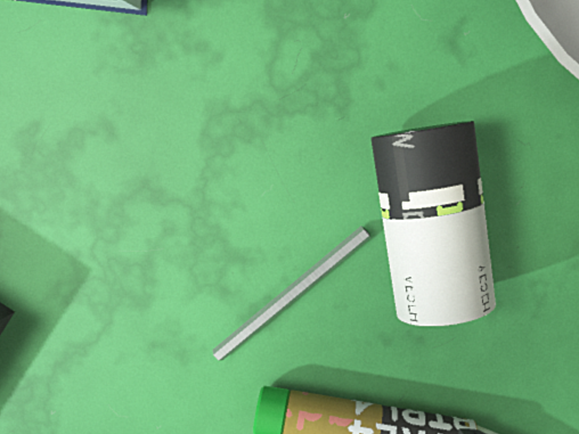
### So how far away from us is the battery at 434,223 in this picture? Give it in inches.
7.6 inches from the camera.

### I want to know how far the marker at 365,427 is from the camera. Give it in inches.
Around 8.7 inches.

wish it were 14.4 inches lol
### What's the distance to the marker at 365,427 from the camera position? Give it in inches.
It's roughly 8.7 inches from the lens.

